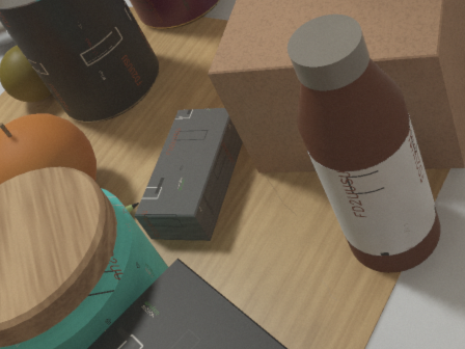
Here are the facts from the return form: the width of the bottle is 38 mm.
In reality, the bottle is 38 mm wide.
